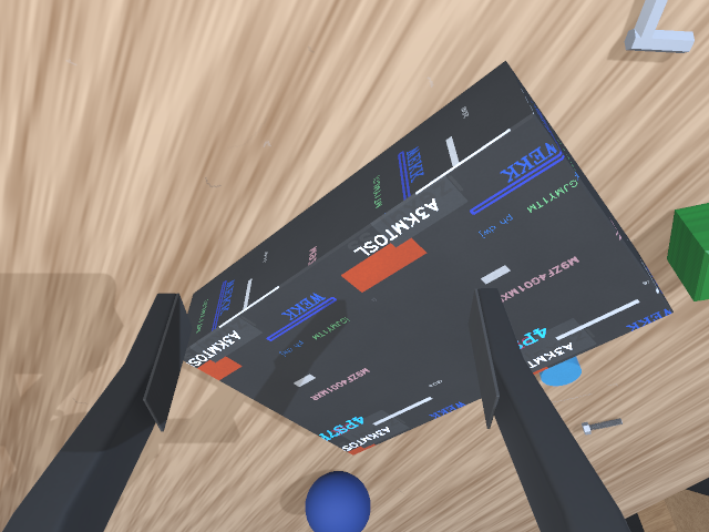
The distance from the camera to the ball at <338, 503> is 337 millimetres.
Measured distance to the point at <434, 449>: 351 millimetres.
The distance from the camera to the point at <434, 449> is 351 millimetres.
